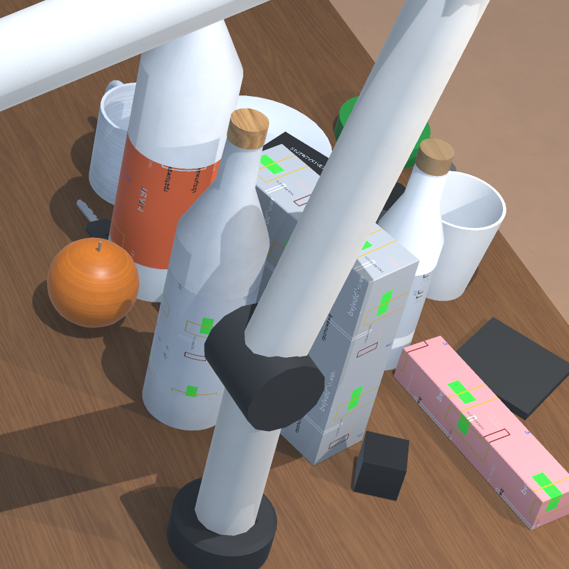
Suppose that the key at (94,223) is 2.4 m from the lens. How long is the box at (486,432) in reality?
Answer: ~0.28 m
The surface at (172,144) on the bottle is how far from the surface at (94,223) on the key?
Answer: ~0.28 m
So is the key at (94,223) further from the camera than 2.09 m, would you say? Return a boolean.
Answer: true
